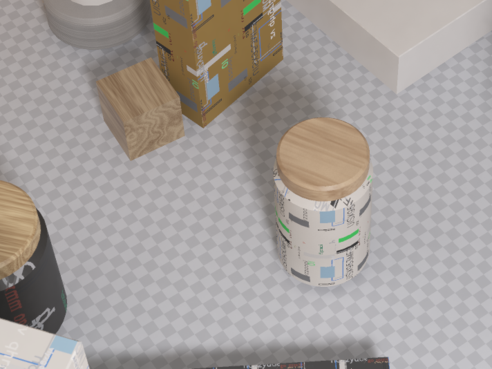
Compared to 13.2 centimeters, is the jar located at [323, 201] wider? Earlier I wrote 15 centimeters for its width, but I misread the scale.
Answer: no
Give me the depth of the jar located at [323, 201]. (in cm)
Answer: Looks like 81.2 centimeters.
